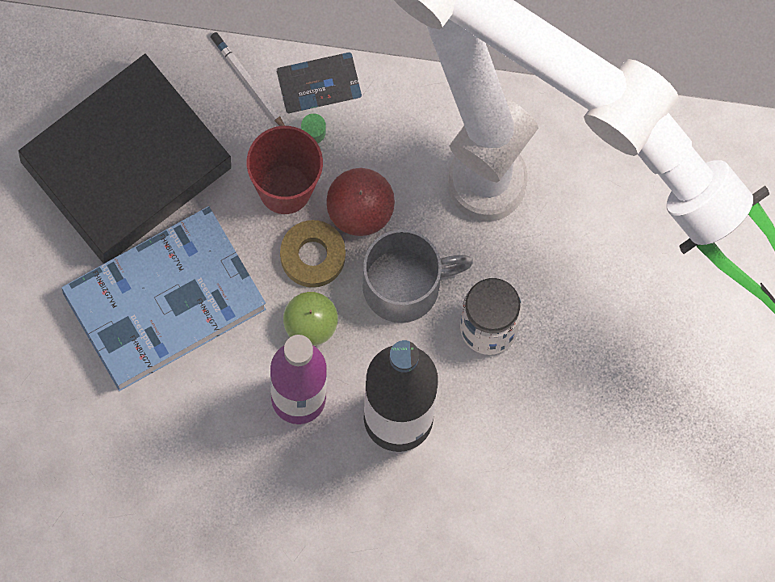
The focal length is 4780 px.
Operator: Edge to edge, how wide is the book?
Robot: Roughly 0.13 metres.
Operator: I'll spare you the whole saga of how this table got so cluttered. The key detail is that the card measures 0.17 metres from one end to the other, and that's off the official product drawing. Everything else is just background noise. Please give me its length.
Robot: 0.17 metres end to end.
